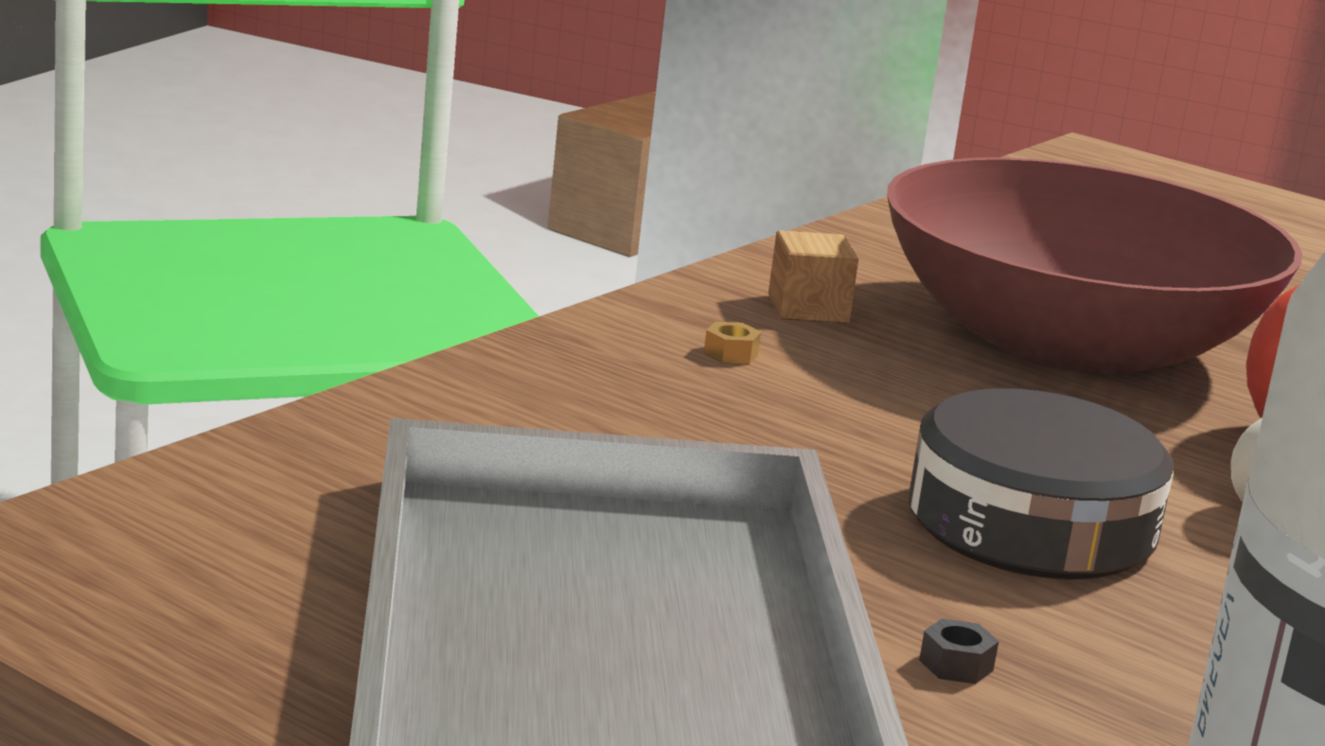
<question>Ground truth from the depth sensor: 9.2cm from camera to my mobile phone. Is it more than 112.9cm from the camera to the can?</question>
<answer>Nope</answer>
